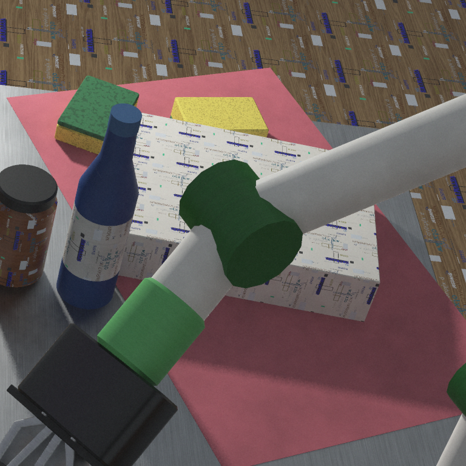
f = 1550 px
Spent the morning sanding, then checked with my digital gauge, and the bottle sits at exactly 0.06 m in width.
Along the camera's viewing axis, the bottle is 1.55 m out.
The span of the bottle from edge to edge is 0.06 m.
